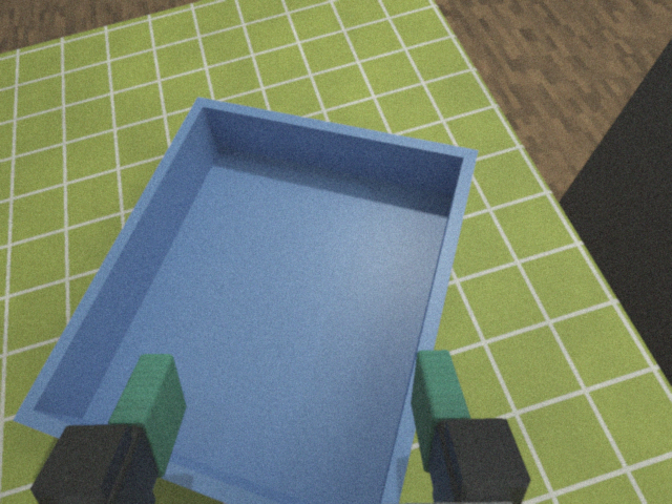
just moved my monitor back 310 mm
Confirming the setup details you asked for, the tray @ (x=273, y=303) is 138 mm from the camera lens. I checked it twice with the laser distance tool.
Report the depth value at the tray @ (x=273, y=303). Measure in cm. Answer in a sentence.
I'll go with the given 13.8 cm.

